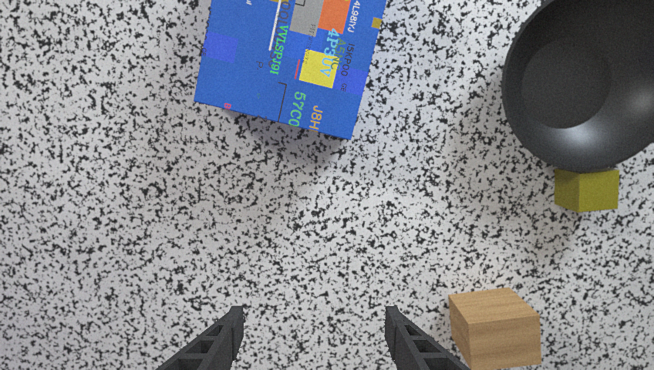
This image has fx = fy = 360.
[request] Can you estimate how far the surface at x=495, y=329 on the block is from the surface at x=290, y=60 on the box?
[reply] 26.2 cm
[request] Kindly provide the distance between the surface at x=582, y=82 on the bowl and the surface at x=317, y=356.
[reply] 34 cm
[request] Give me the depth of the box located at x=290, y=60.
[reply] 25.2 cm
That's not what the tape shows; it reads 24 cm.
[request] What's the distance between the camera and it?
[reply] 24 cm
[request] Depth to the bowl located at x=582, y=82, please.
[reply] 28.8 cm
